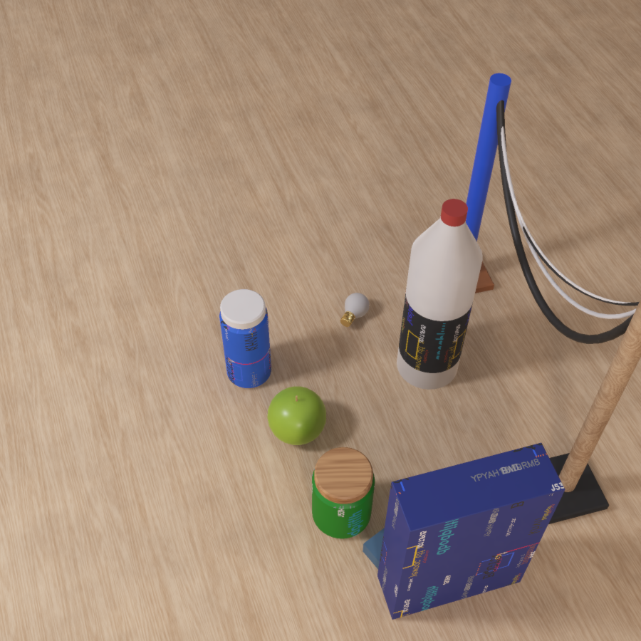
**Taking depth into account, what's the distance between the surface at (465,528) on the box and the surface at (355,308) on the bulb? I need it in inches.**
Going straight from the surface at (465,528) on the box to the surface at (355,308) on the bulb covers 18.7in.

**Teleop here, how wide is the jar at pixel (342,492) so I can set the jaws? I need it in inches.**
The physical width of the jar at pixel (342,492) comes out to 2.8in.

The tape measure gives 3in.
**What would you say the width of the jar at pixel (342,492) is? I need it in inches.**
For the jar at pixel (342,492), the width is 3in.

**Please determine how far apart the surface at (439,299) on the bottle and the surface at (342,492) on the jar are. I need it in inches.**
Straight-line distance, the surface at (439,299) on the bottle to the surface at (342,492) on the jar: 10.9in.

